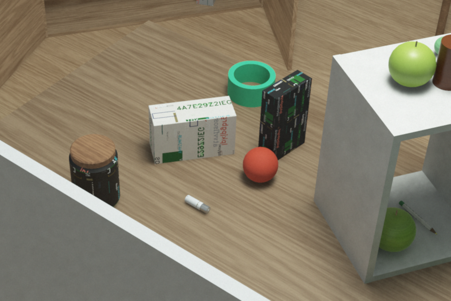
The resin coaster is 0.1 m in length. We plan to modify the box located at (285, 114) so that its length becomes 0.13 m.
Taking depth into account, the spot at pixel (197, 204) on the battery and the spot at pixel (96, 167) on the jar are 0.21 m apart.
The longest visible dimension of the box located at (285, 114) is 0.17 m.
